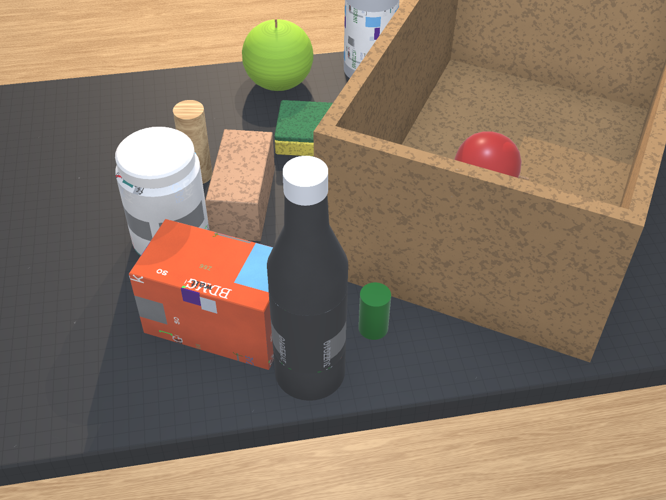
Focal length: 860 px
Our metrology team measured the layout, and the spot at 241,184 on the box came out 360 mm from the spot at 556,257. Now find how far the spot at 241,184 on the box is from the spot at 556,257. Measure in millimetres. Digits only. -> 360
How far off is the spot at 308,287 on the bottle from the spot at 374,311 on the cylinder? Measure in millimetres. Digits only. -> 155
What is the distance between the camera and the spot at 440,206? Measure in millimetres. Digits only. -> 815
